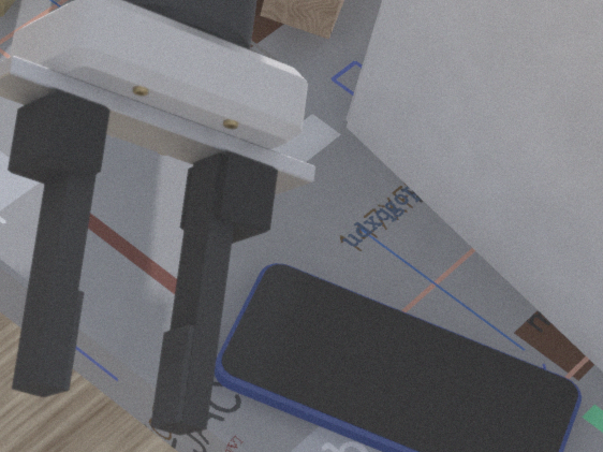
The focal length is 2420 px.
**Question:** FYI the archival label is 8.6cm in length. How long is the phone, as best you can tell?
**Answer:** About 14.6cm

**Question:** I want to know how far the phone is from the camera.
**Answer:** About 100.5cm

